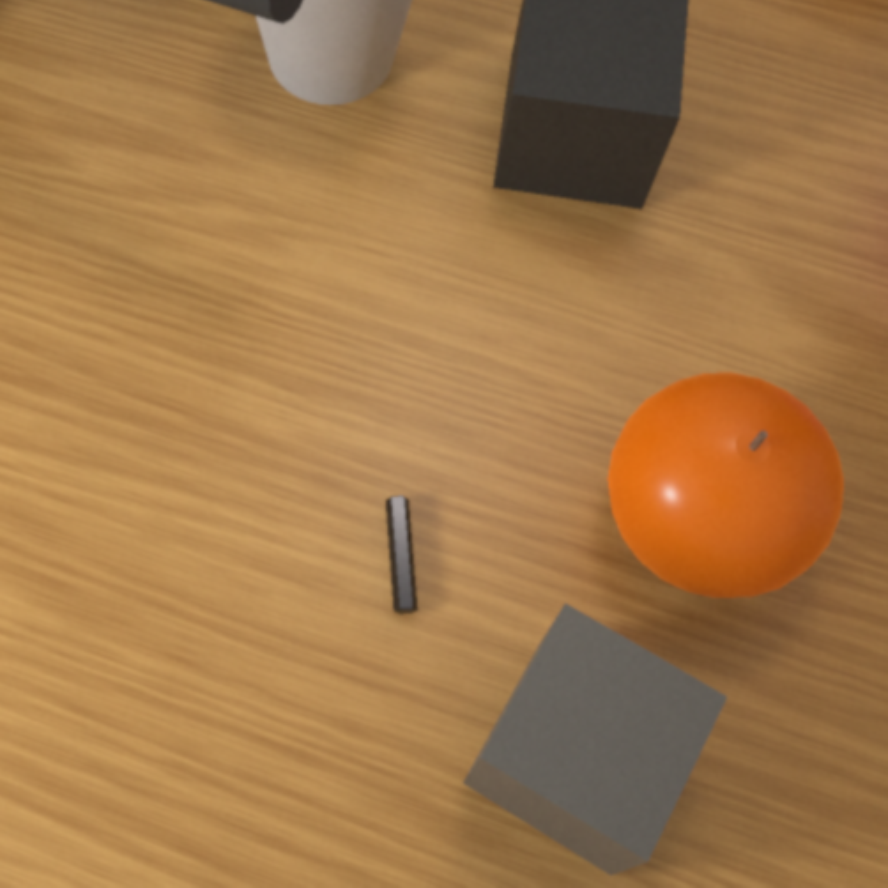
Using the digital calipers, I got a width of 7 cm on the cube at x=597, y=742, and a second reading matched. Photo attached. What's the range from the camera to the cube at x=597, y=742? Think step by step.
Real size = 7.0 cm (from the question)
Opposite edges: (511, 695), (680, 792)
Apparent size = sqrt((680 - 511)^2 + (792 - 695)^2) = 195 px
Focal length: about 1340 px
Depth = focal length * real size / apparent size = 1340 * 7.0 / 195 = 48.1 cm
